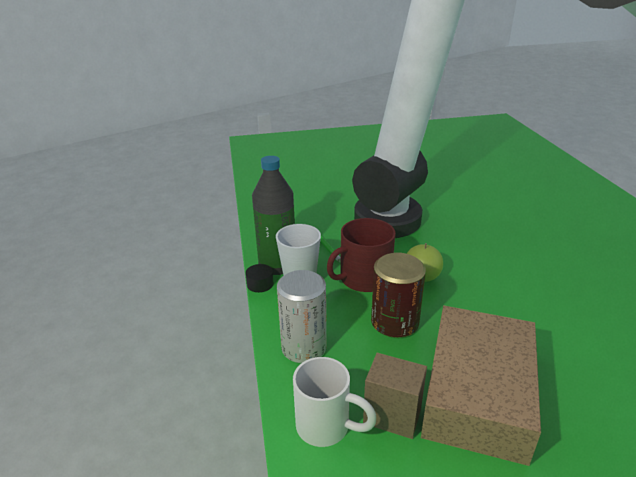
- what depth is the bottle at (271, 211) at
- 32.5 inches
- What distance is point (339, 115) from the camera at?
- 142.4 inches
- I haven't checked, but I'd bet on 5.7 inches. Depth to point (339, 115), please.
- 142.4 inches
